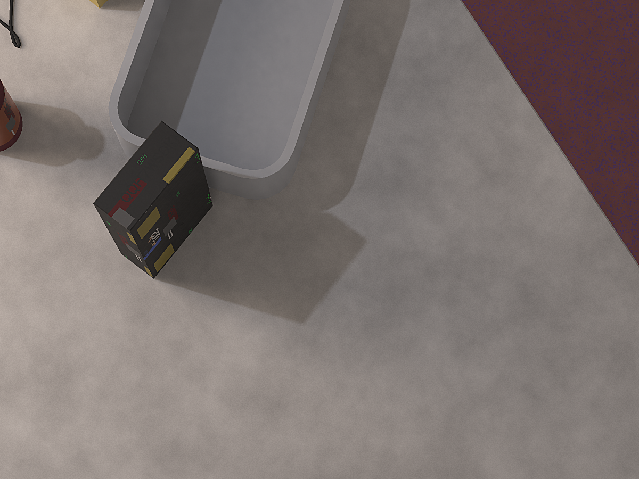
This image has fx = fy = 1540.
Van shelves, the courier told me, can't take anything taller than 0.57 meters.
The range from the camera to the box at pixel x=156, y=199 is 1.22 meters.
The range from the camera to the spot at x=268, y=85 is 1.43 meters.
